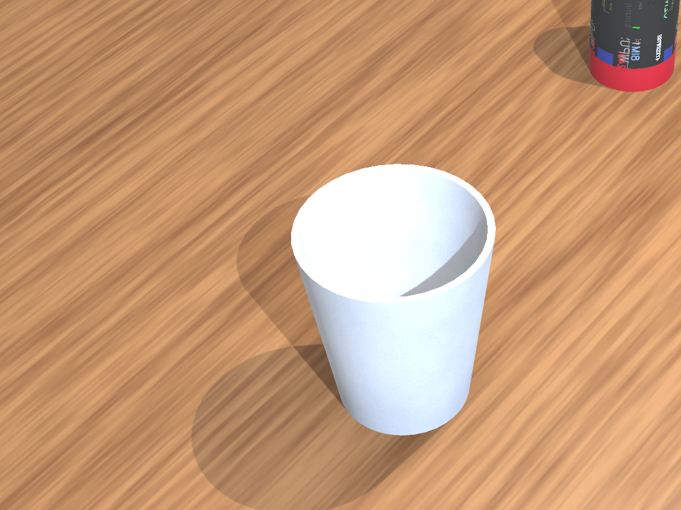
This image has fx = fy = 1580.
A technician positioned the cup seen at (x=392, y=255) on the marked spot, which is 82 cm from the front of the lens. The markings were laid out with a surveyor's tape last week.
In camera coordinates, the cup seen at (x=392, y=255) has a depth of 82 cm.
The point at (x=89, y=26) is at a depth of 109.6 cm.
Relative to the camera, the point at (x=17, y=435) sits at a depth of 82.8 cm.
